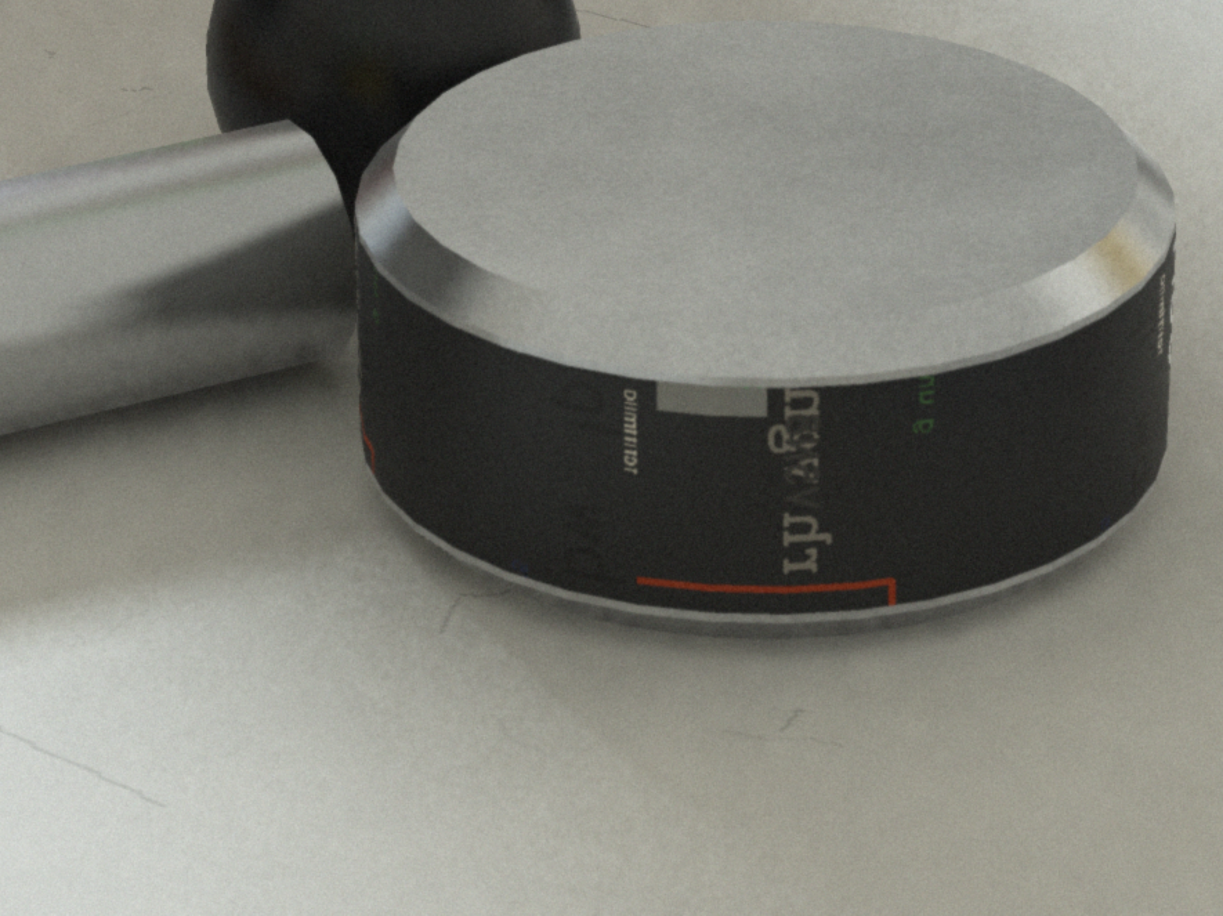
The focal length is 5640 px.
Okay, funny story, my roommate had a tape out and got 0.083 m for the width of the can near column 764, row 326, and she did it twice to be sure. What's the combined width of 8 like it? 0.664 m
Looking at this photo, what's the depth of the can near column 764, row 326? 0.548 m
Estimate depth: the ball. 0.621 m
